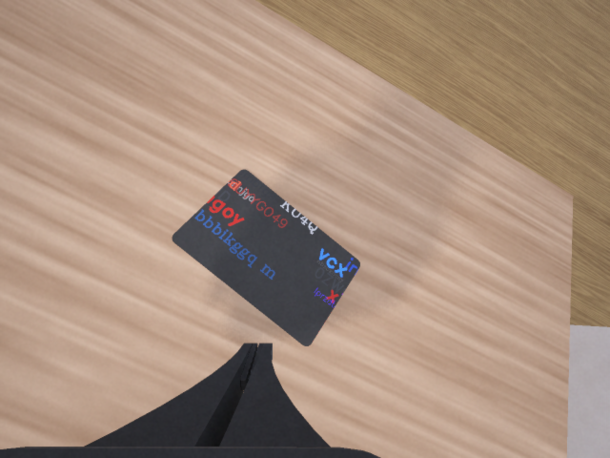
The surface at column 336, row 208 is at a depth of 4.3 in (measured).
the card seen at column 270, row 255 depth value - 3.8 in
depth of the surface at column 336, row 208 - 4.3 in
